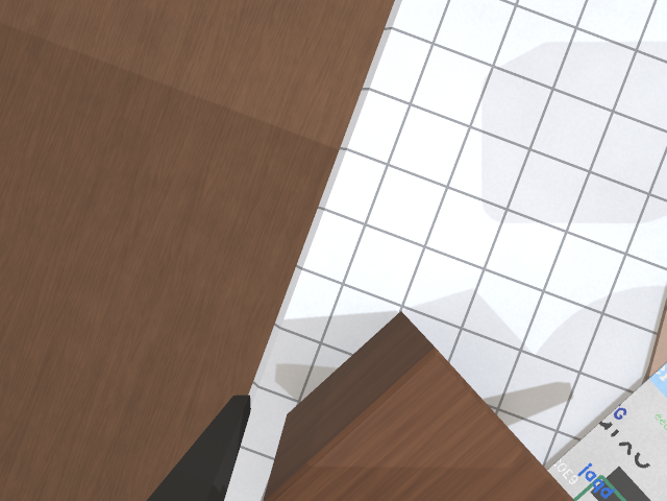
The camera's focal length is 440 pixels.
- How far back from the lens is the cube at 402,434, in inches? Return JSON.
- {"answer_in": 3}
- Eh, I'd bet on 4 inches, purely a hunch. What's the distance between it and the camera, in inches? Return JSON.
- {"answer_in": 3}
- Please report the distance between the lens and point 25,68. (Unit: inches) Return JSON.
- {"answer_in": 37}
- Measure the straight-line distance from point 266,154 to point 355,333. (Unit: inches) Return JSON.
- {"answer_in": 34}
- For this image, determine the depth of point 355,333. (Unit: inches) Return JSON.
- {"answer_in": 5}
